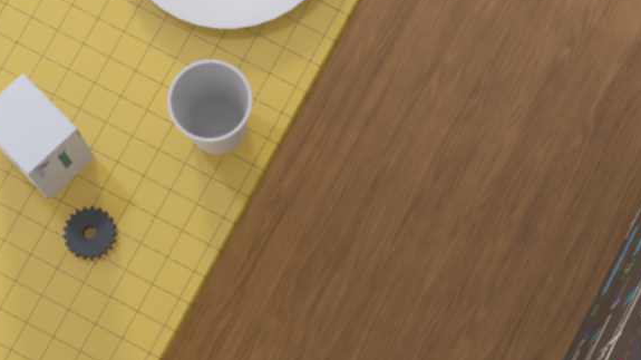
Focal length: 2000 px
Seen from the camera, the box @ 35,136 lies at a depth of 1.79 m.
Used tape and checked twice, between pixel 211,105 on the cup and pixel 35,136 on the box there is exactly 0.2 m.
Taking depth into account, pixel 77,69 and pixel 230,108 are 0.16 m apart.
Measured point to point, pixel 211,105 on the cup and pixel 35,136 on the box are 0.2 m apart.
